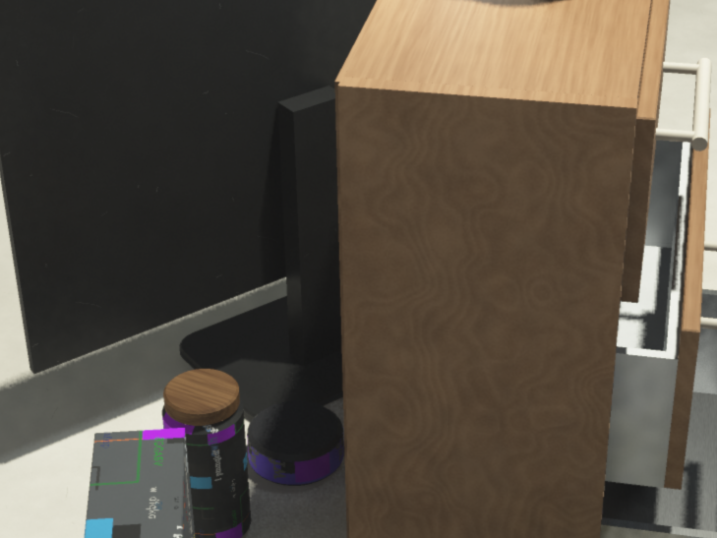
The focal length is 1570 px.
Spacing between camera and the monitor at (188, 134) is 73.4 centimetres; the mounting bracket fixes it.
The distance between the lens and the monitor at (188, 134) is 73.4 centimetres.
